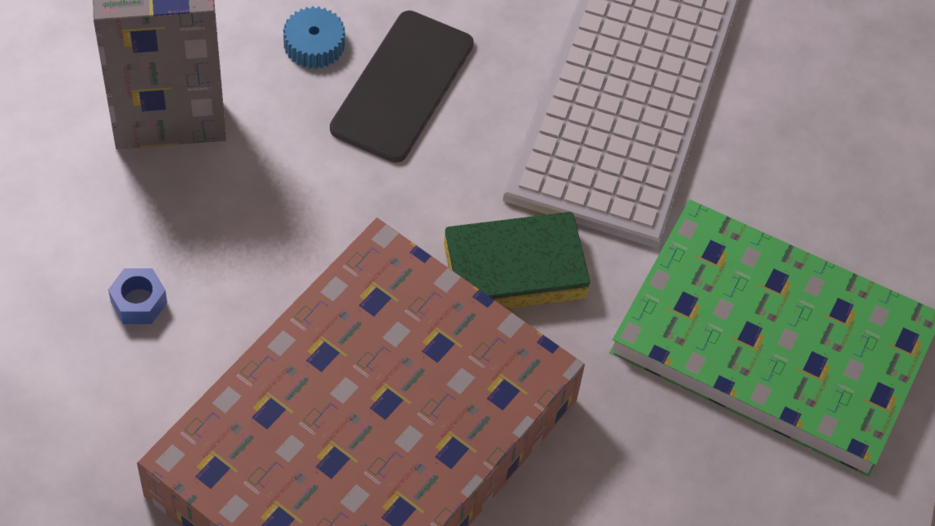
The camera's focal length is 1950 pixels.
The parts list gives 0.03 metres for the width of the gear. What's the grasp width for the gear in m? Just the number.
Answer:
0.03
